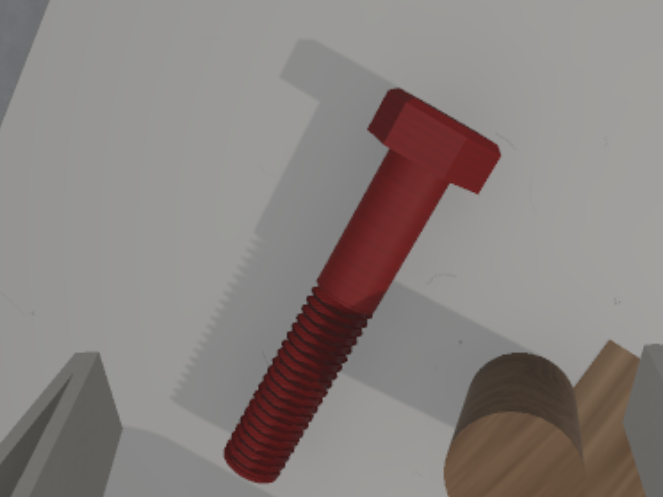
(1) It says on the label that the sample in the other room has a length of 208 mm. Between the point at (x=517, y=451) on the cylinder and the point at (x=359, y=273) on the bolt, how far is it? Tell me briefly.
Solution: Around 66 mm.
